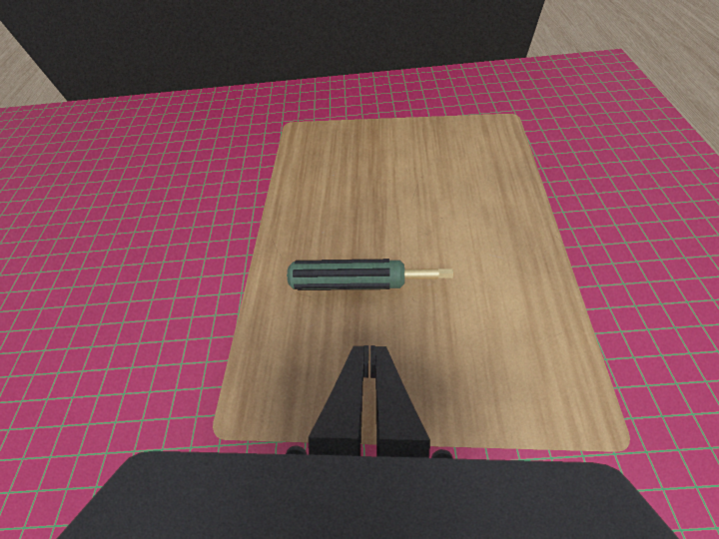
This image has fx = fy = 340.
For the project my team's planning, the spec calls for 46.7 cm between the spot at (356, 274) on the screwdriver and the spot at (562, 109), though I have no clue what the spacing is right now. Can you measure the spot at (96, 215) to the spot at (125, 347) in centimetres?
Looks like 14 cm.
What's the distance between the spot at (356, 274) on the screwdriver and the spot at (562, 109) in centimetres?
Roughly 27.6 cm in a straight line.
